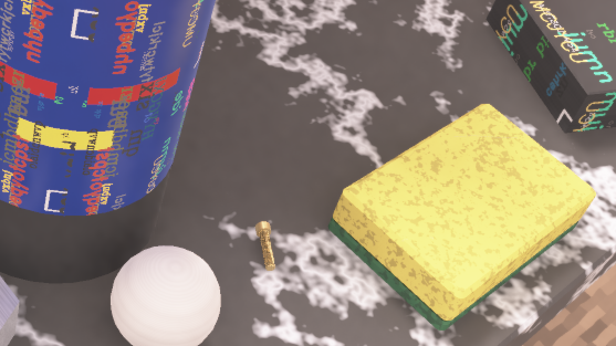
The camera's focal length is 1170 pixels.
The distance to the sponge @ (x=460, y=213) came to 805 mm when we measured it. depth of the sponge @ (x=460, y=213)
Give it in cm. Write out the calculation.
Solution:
Distance from the camera ≈ 80.5 cm (as stated)
Answer: 80.5 cm
